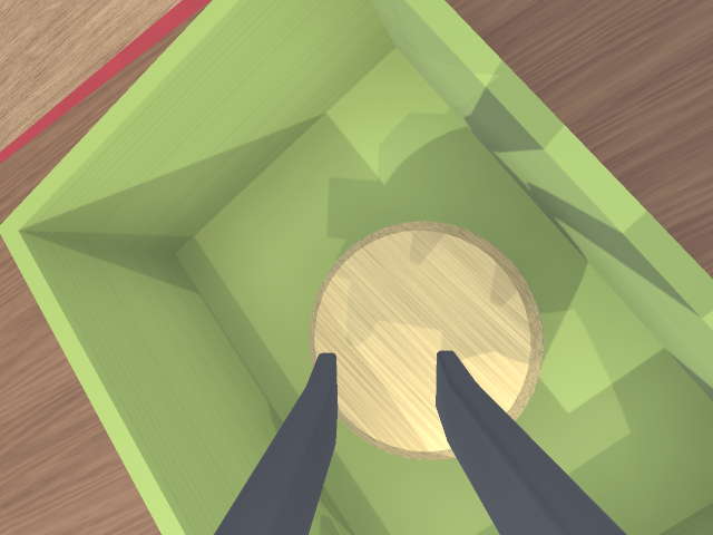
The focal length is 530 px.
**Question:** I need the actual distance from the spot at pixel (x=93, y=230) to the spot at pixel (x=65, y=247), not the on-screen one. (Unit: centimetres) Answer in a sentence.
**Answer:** The distance from the spot at pixel (x=93, y=230) to the spot at pixel (x=65, y=247) is 1.4cm.

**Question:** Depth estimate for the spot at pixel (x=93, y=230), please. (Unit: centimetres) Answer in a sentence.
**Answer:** The depth at the spot at pixel (x=93, y=230) is 20.8cm.

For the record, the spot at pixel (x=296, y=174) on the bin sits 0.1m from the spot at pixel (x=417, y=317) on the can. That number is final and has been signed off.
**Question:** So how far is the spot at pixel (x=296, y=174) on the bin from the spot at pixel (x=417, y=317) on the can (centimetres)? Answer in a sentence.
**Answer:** Measured point to point, the spot at pixel (x=296, y=174) on the bin and the spot at pixel (x=417, y=317) on the can are 10cm apart.

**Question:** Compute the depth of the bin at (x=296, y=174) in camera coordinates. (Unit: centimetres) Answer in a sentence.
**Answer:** The range from the camera to the bin at (x=296, y=174) is 25.1cm.

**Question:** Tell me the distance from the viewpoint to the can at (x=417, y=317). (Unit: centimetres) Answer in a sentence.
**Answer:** The can at (x=417, y=317) sits 19.1cm from the camera.

